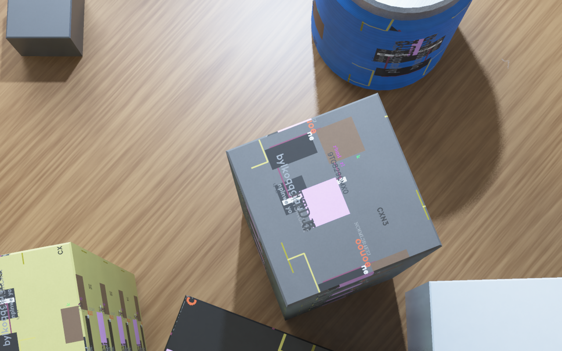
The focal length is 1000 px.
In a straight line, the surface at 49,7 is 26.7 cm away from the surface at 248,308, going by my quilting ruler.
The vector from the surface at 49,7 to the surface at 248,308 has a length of 26.7 cm.
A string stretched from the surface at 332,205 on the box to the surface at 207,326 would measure 16.8 cm.
